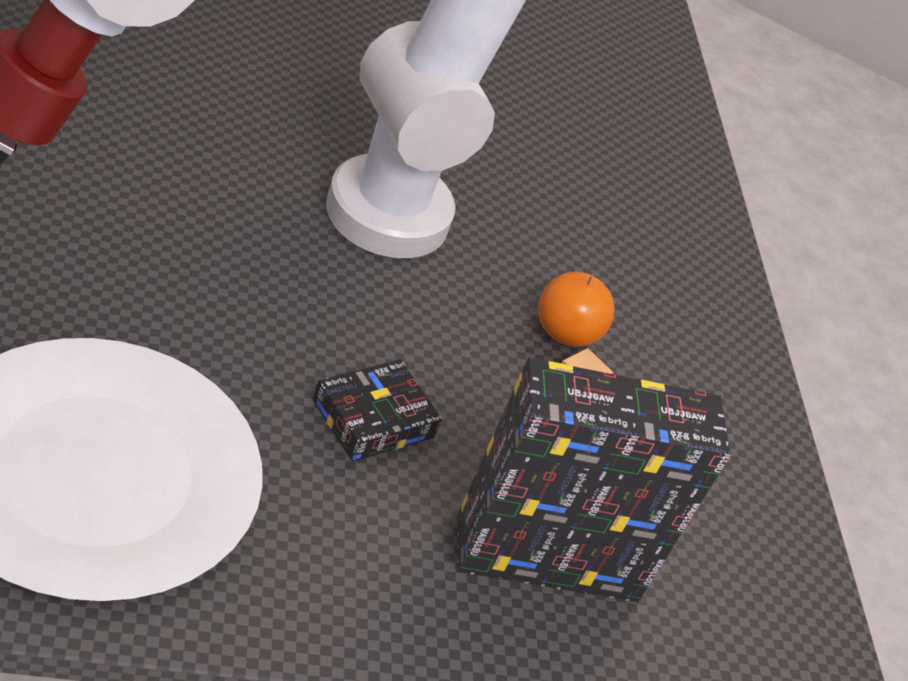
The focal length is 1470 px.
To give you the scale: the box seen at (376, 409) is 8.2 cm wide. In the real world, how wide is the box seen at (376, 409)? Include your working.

Physical span ≈ 8.2 cm (your figure)
There's nothing to calculate: the width is 8.2 cm.
